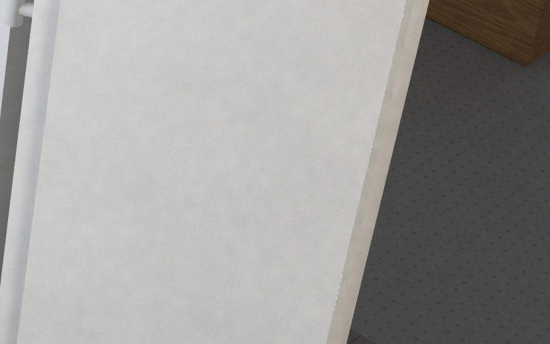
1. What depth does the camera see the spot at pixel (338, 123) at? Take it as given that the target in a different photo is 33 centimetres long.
About 100.7 centimetres
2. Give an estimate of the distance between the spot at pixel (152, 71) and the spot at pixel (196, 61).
About 2.3 centimetres
